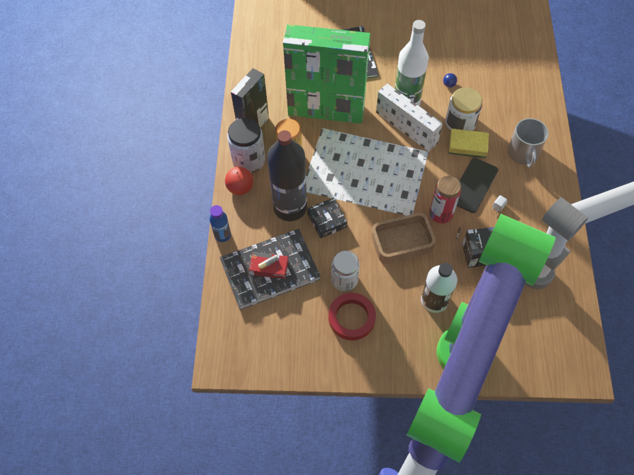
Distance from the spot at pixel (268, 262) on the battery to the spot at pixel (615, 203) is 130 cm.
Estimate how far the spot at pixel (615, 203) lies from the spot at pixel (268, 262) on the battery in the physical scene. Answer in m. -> Straight line: 1.3 meters.
